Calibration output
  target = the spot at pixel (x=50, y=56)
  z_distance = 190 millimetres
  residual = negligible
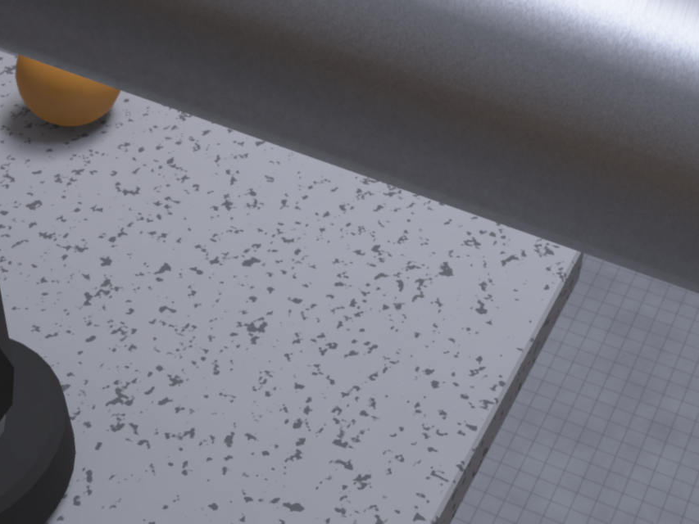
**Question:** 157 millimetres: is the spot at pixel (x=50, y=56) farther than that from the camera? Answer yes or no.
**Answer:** yes

